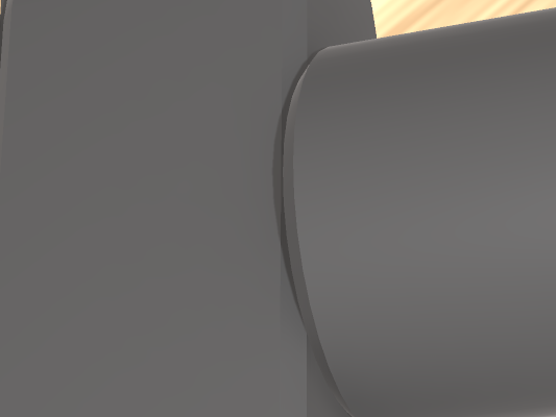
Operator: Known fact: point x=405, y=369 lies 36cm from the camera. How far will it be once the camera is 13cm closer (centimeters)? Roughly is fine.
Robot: 23cm
